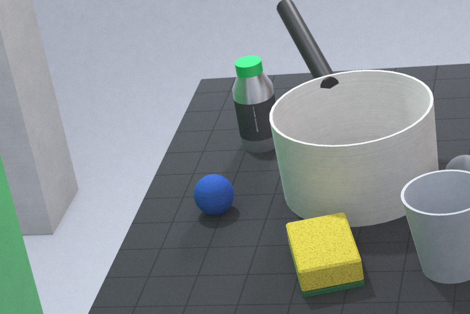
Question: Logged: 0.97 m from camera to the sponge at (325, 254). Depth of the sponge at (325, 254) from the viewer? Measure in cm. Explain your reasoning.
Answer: Depth = 97.0 cm (given)
No estimate is needed, so the answer is 97.0 cm.
